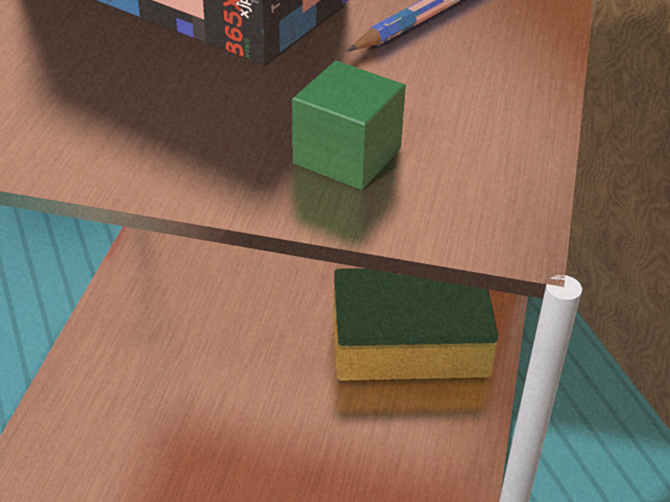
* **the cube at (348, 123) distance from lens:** 13.4 inches
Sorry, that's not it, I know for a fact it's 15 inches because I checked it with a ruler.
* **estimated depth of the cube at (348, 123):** 15 inches
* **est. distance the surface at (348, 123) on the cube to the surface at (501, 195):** 2.6 inches
